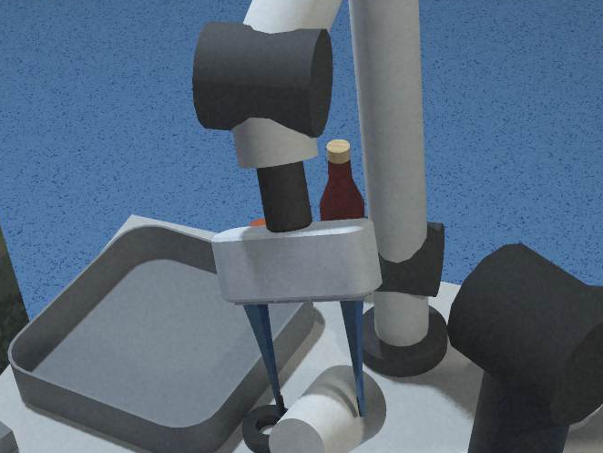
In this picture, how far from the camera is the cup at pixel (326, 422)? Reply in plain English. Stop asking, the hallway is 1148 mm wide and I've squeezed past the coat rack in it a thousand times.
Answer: The camera sees the cup at pixel (326, 422) at a depth of 1055 mm.
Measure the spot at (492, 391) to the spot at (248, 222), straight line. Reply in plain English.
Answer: From the spot at (492, 391) to the spot at (248, 222) it is 2188 mm.
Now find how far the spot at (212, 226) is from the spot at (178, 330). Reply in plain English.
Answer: Measured in 3D, the distance from the spot at (178, 330) to the spot at (212, 226) is 1538 mm.
